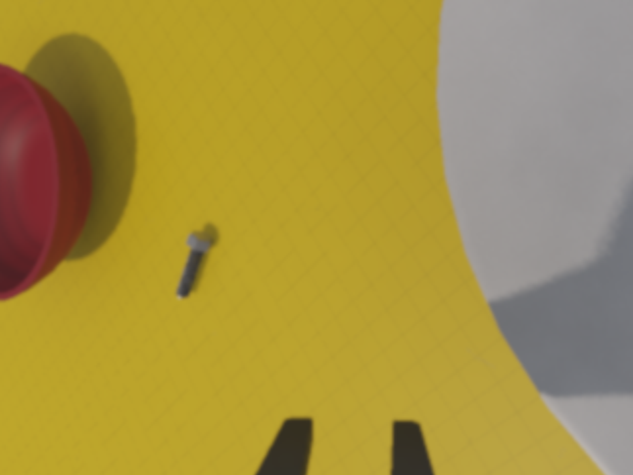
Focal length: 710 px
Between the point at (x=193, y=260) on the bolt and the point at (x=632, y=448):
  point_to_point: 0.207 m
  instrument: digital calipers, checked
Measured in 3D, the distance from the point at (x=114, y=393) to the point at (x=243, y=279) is 0.116 m.
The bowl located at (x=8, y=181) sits 0.426 m from the camera.
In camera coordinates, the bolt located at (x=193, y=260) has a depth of 0.332 m.
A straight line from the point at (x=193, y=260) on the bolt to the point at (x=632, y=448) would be 0.207 m long.
